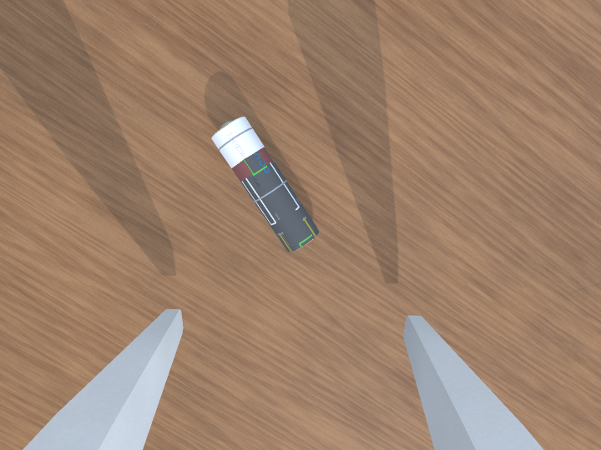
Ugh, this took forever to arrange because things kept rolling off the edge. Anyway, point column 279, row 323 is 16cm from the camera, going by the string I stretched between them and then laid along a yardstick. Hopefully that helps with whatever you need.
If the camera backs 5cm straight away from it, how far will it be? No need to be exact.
That comes to 21cm.
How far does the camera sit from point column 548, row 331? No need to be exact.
The camera is 16cm from point column 548, row 331.
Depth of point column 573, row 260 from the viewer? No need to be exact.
15cm.
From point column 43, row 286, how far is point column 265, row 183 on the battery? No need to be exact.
It comes to 10cm.
